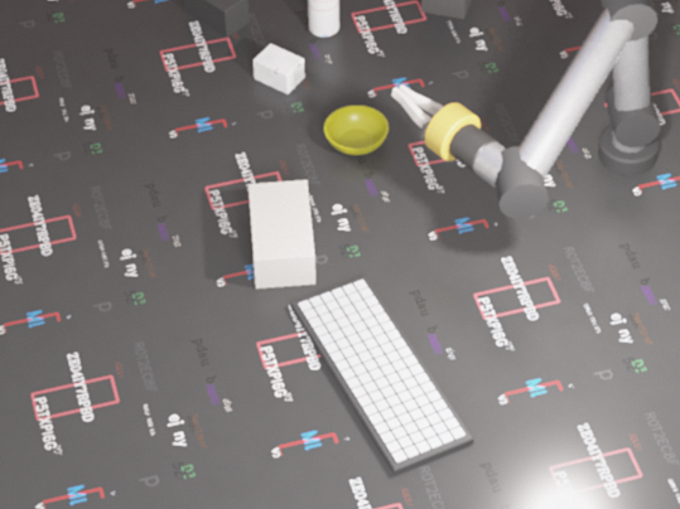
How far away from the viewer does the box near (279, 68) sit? 3.44 metres
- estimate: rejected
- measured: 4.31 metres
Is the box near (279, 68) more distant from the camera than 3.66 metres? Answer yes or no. yes
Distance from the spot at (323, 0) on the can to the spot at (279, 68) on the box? 0.19 metres
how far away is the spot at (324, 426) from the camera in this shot 3.73 metres
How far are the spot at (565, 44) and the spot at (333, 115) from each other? 0.57 metres
